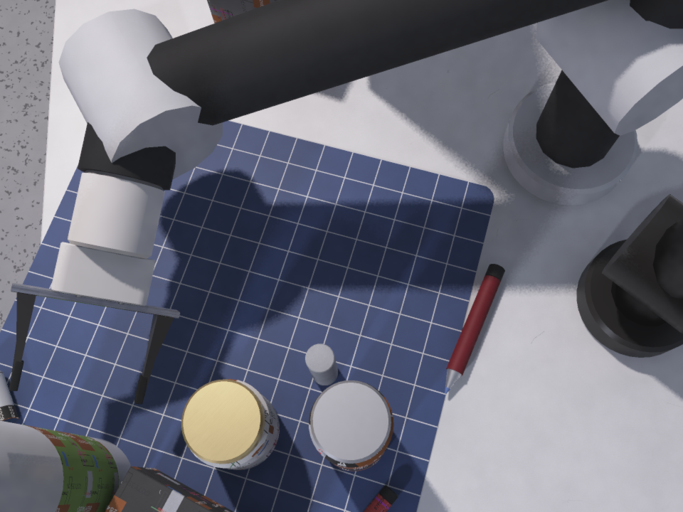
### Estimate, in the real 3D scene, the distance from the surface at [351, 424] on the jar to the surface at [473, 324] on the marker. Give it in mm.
Approx. 204 millimetres

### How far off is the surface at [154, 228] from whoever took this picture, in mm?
Approx. 572 millimetres

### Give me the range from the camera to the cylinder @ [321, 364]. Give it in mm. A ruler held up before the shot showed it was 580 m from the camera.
580 m can't be right. It looks like about 583 millimetres.

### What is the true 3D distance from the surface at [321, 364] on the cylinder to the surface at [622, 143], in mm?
Approx. 380 millimetres

